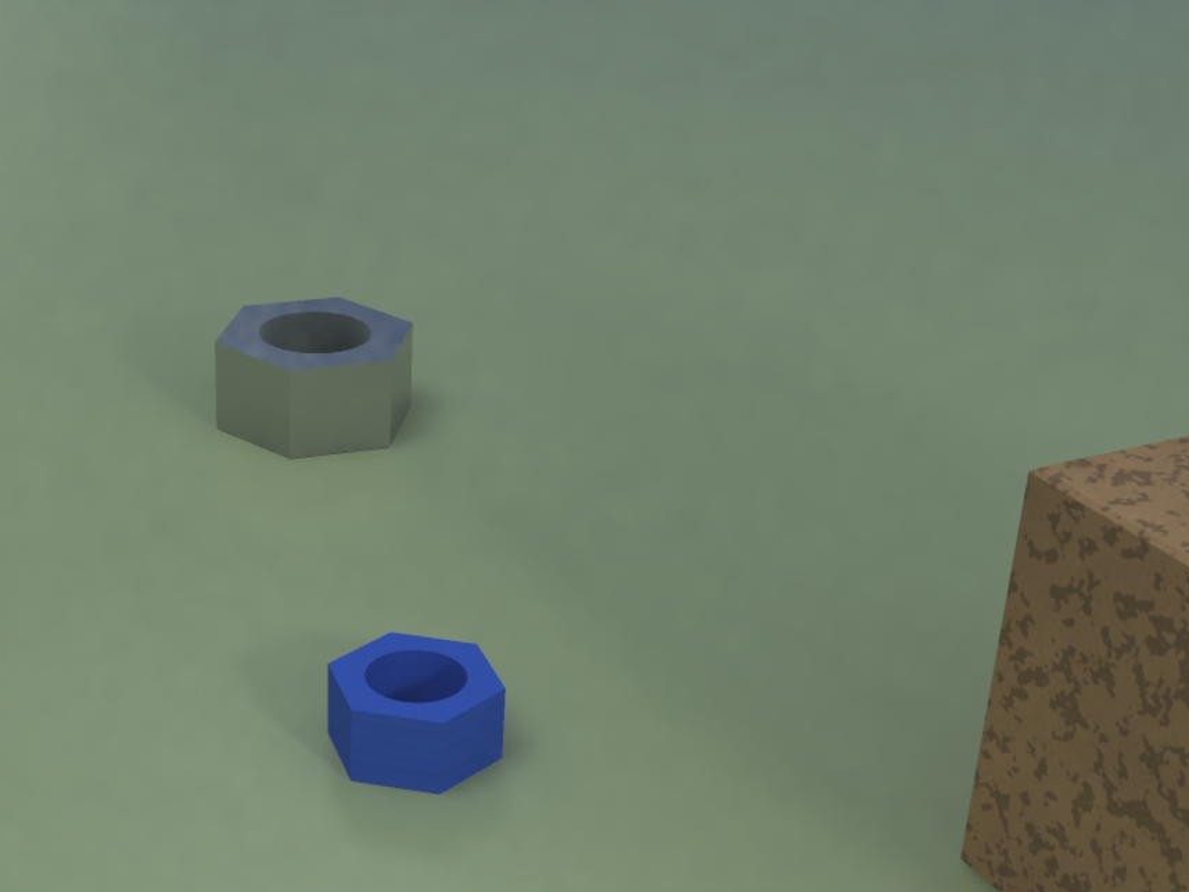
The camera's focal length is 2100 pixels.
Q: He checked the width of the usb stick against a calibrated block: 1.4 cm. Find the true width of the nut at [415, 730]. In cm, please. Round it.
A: approximately 3 cm
